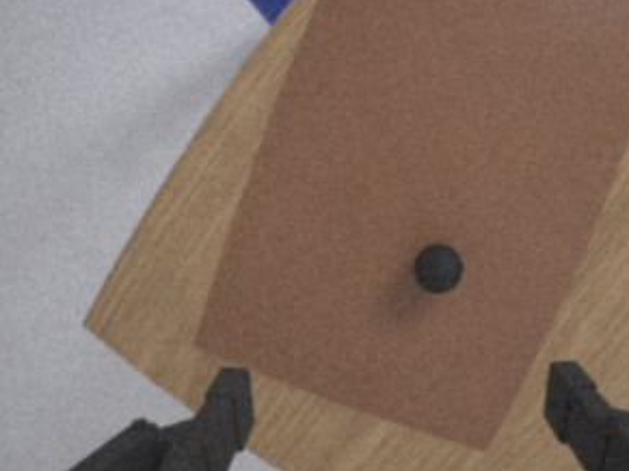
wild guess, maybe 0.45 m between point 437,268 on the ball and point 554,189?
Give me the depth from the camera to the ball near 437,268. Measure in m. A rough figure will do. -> approximately 0.38 m
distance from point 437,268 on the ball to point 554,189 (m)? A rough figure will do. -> approximately 0.12 m
